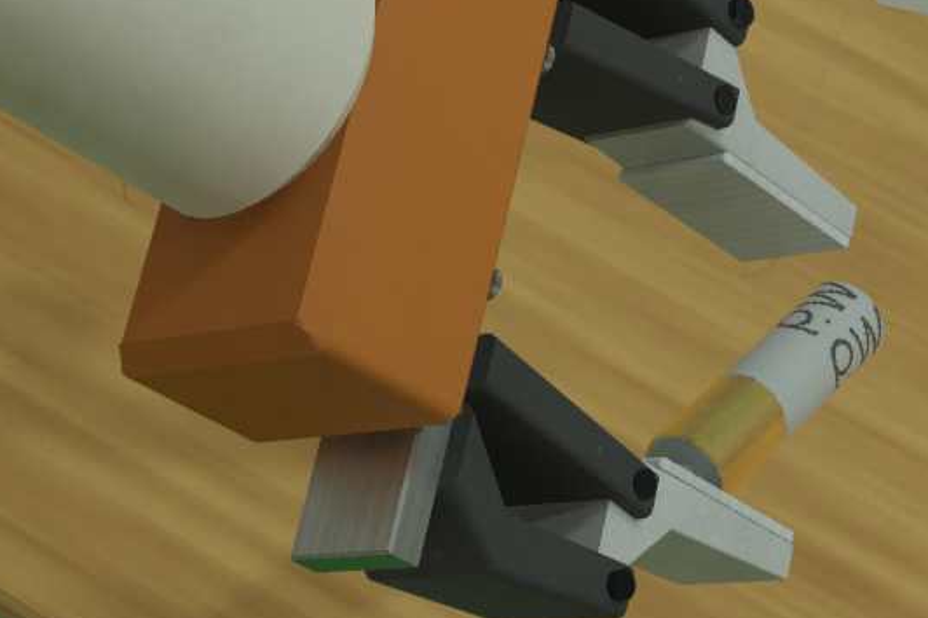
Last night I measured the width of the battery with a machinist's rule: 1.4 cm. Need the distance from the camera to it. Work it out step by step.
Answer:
True span = 1.4 cm (from the question)
Edge pixels: (739, 359), (801, 423)
Apparent span = √((801 − 739)² + (423 − 359)²) = 89 px
Focal length ≈ 2930 px
Depth = focal length × true span ÷ apparent span = 2930 × 1.4 ÷ 89 = 46.1 cm
